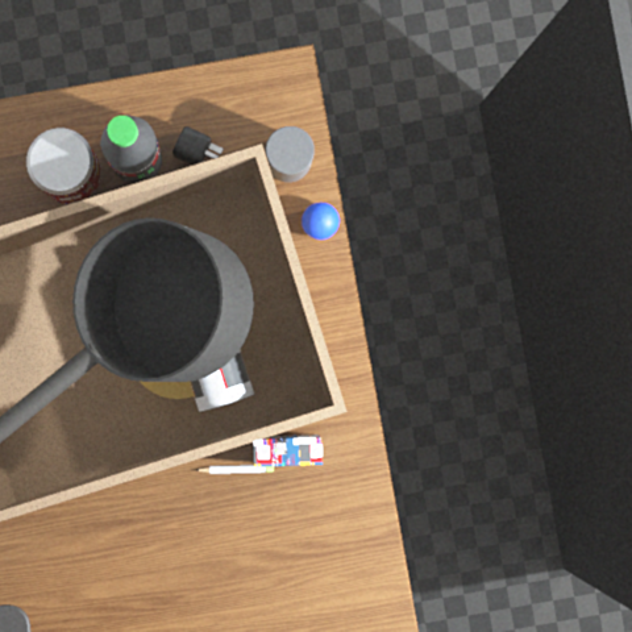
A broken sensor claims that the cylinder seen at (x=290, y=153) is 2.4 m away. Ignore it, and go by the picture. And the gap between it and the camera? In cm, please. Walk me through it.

Physical size: about 5.2 cm
Endpoints: (266, 154), (312, 154)
Size in the image = 312 - 266 = 46 px
Focal length: about 1670 px
Depth = focal length * physical size / size in the image = 1670 * 5.2 / 46 = 188.8 cm
